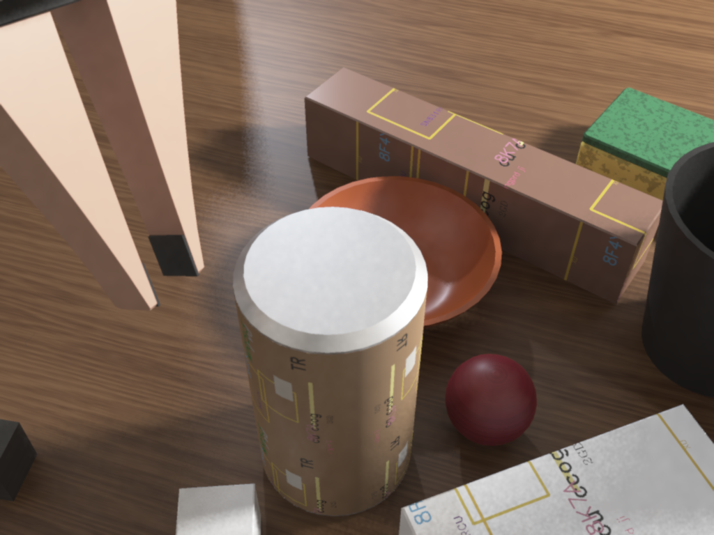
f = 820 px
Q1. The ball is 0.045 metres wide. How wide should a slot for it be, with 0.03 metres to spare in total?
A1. 0.075 metres

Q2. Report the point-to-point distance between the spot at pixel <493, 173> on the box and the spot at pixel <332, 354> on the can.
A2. 0.232 metres

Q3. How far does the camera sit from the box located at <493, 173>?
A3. 0.495 metres

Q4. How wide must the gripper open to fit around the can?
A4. 0.073 metres

